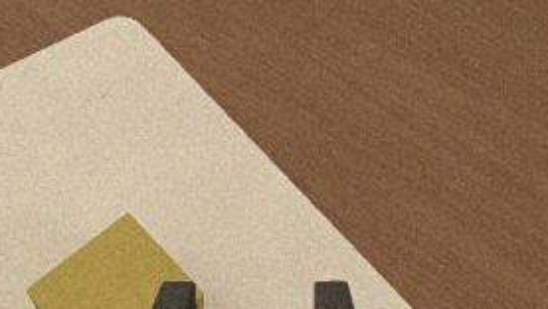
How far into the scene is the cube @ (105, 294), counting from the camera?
Roughly 8.7 in.
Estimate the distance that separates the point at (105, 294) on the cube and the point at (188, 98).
Roughly 5 in.
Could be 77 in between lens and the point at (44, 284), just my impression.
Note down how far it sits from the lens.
Roughly 8.7 in.
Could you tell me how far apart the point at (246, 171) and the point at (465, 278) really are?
Roughly 4.4 in.
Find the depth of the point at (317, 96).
Roughly 13 in.
